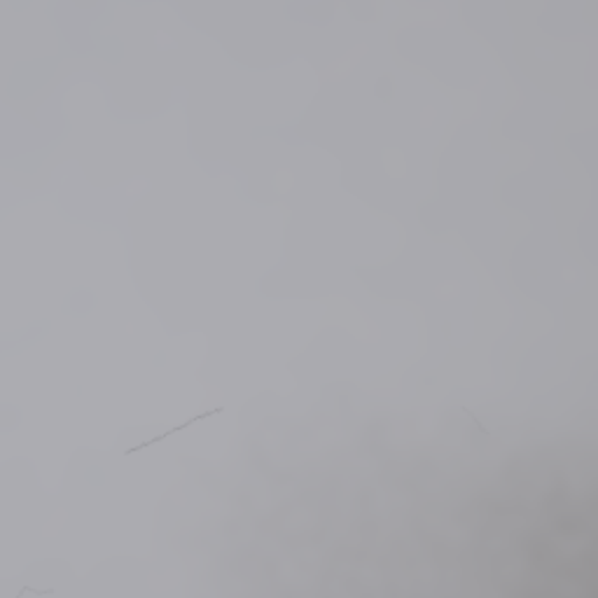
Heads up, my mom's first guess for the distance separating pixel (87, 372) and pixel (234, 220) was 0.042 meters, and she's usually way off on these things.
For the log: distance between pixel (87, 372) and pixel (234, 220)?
0.035 meters.
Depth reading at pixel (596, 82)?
0.205 meters.
